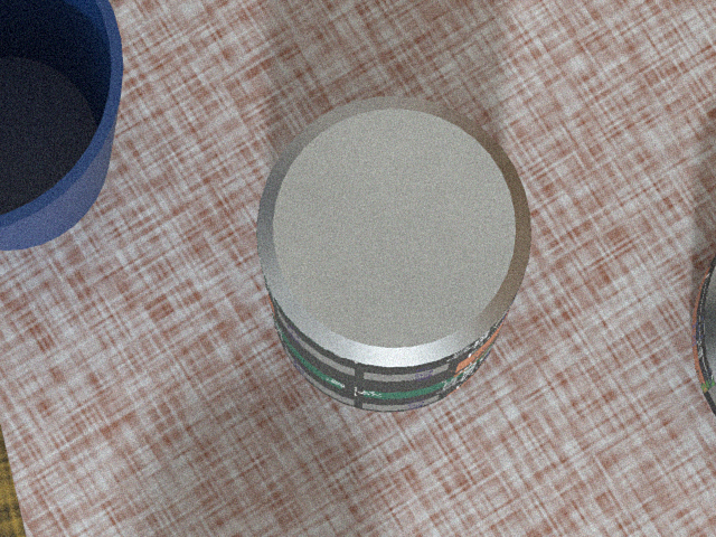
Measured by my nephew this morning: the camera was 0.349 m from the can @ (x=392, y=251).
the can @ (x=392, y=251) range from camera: 0.349 m
